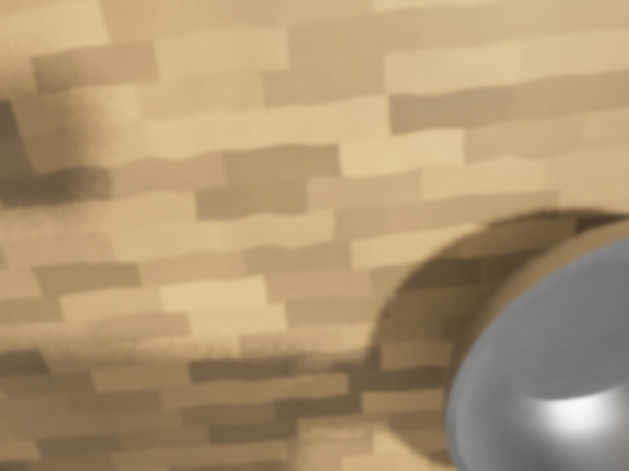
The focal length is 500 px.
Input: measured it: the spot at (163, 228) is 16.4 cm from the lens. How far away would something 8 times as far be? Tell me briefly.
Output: That would be 131.2 cm.
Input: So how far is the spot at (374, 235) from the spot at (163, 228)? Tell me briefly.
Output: 7.1 cm
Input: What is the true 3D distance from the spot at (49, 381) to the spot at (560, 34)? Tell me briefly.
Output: 21.1 cm
